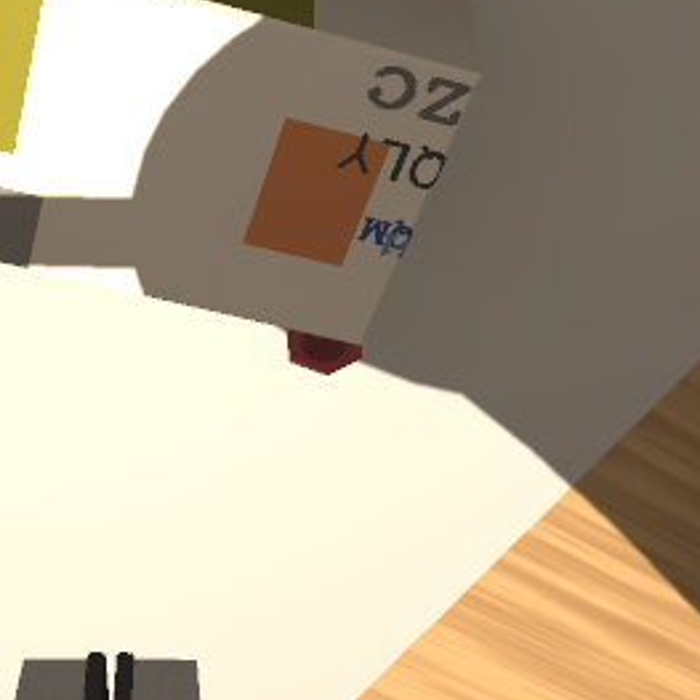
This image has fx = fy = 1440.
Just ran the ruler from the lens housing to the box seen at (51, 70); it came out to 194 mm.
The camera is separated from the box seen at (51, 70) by 194 mm.
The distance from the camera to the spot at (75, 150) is 202 mm.
